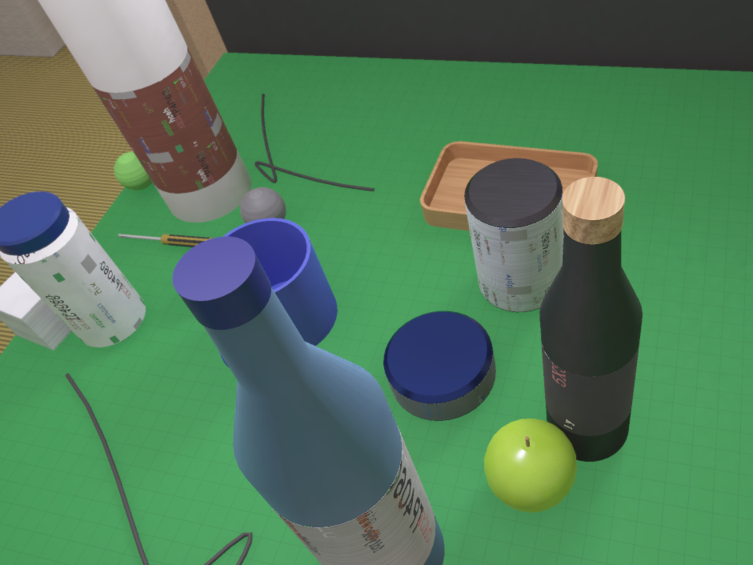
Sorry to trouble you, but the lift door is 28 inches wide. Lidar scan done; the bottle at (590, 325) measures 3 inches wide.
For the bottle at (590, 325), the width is 3 inches.
